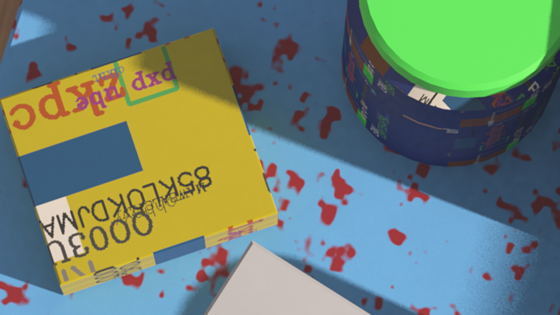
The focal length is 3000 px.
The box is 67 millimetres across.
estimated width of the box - 67 millimetres
